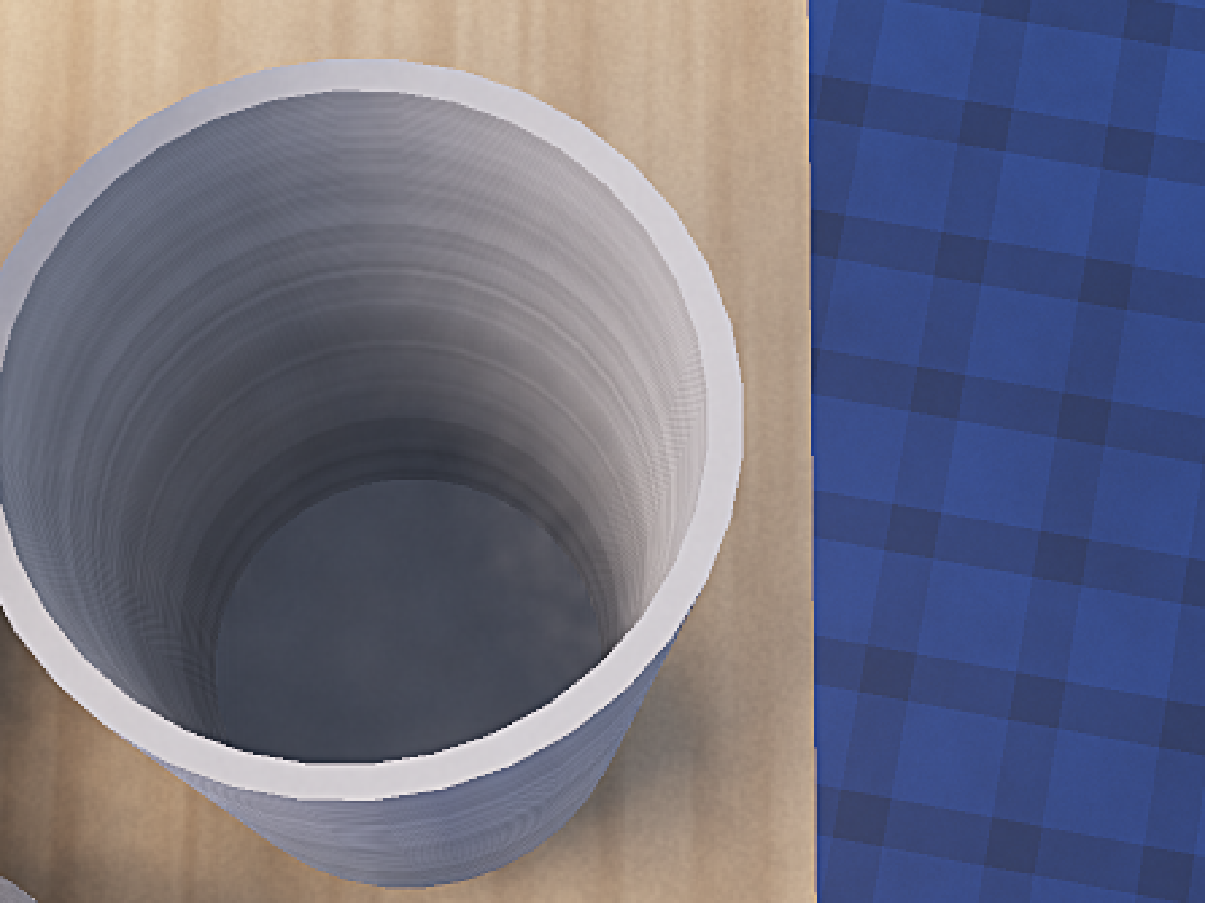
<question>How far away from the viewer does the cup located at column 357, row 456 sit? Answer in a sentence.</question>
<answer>The z-distance from the camera to the cup located at column 357, row 456 is 14.8 inches.</answer>
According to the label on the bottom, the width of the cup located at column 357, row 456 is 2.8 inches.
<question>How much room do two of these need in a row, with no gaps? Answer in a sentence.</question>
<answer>Going by the figure you gave, it's 5.6 inches.</answer>
